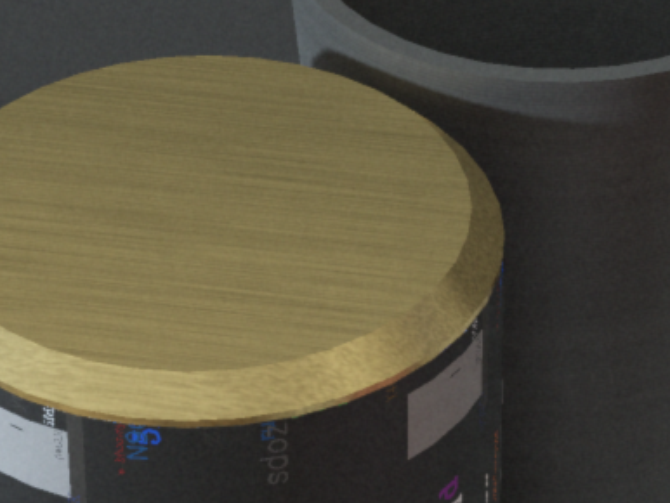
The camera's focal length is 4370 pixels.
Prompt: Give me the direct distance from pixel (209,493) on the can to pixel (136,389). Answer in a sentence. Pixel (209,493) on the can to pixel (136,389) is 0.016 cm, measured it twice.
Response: 0.016 cm can't be right. It looks like about 0.016 m.

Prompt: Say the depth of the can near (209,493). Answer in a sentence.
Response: It's 0.508 m away.

